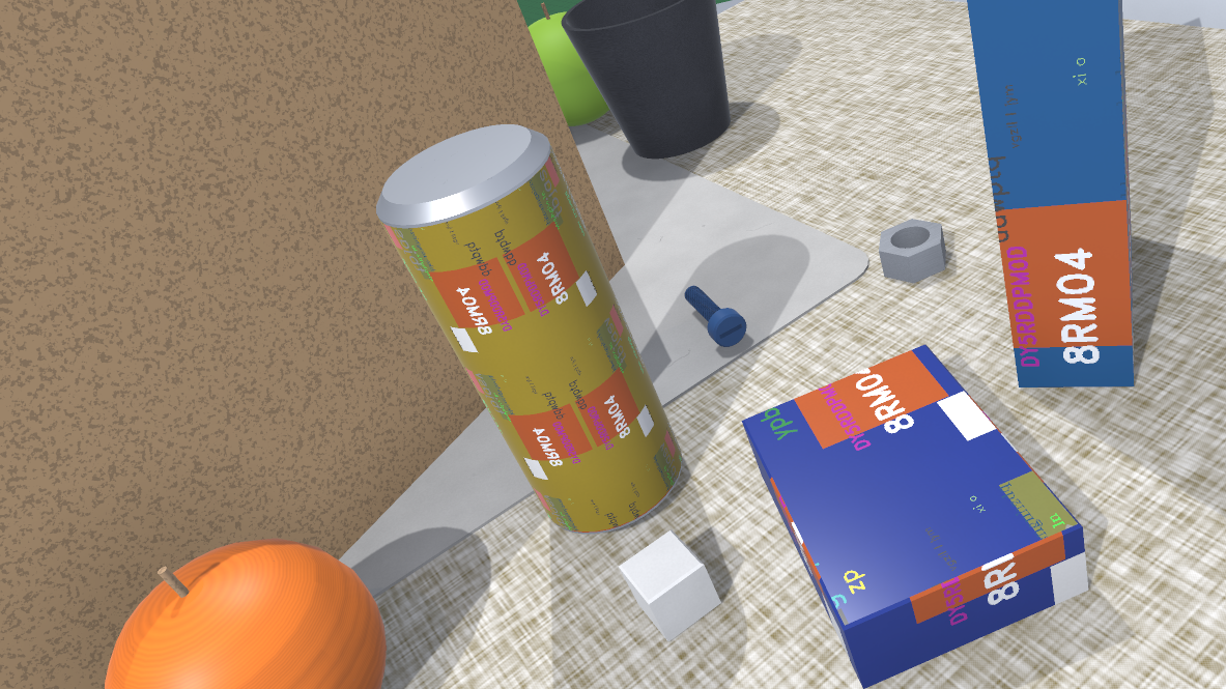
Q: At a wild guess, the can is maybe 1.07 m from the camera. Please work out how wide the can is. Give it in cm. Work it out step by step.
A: Depth ≈ 29.0 cm
Edge pixels: (464, 368), (613, 294)
Size in pixels = √((613 − 464)² + (368 − 294)²) = 166 px
Focal length ≈ 950 px
True size = depth × size in pixels ÷ focal length = 29.0 × 166 ÷ 950 = 5.1 cm
